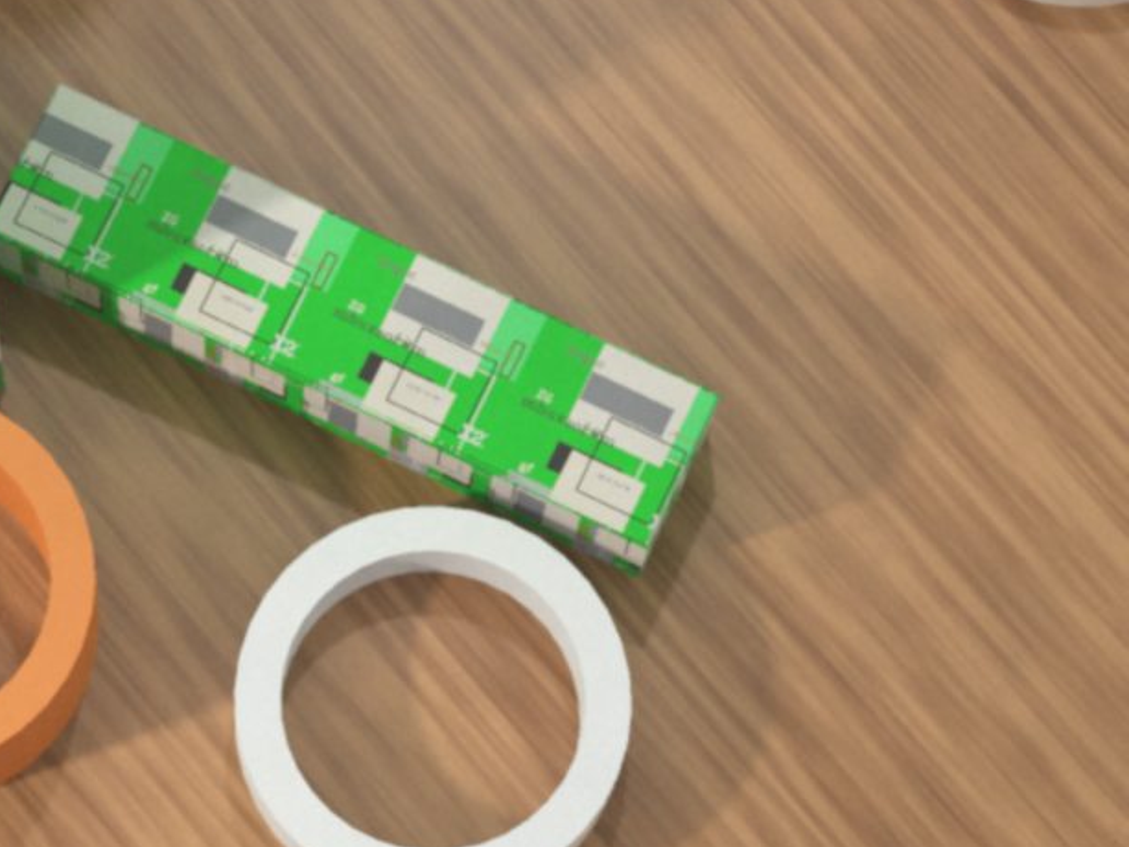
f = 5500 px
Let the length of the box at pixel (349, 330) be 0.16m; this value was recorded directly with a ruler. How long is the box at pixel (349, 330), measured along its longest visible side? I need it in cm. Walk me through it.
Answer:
Physical size = 16.0 cm (from the question)
Answer: 16.0 cm
